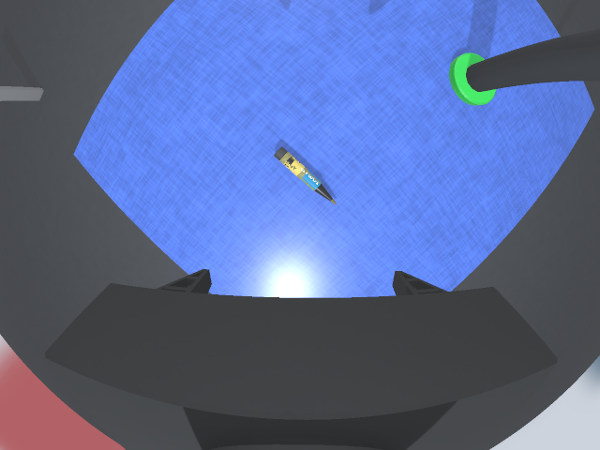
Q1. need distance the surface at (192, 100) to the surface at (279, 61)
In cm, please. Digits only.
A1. 14.8

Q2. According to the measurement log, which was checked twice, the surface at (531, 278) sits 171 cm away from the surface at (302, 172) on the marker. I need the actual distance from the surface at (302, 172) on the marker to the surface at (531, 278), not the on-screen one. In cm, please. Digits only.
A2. 171

